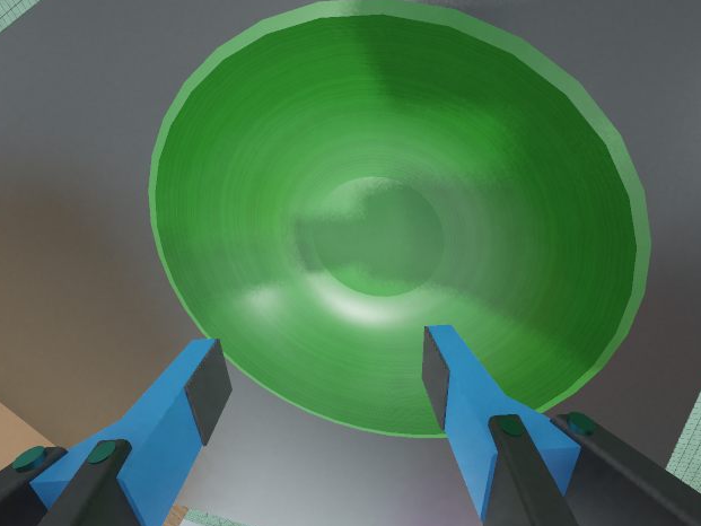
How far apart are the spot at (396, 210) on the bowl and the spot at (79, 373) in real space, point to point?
Approx. 50.9 centimetres
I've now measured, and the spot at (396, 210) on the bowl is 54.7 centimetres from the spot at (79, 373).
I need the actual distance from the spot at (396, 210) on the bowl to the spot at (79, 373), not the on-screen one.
54.7 centimetres
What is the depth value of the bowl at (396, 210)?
Approx. 15.7 centimetres
